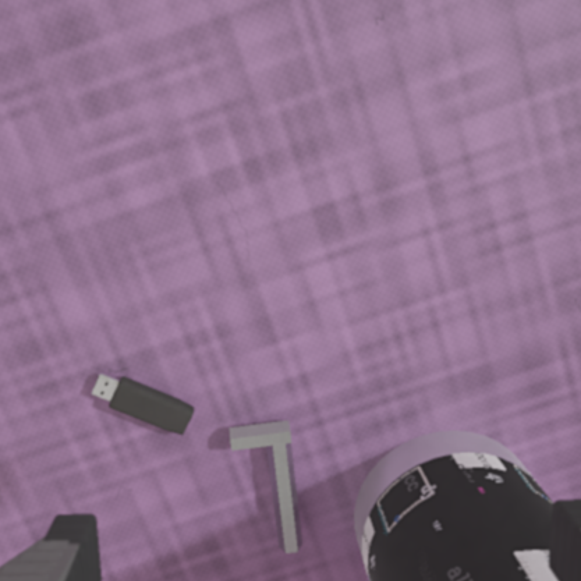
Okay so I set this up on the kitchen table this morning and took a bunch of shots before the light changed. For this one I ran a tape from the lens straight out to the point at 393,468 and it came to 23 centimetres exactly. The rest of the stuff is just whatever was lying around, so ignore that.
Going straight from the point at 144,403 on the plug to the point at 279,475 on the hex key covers 5 centimetres.
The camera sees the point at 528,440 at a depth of 24 centimetres.
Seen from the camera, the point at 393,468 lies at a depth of 23 centimetres.
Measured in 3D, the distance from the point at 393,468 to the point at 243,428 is 5 centimetres.
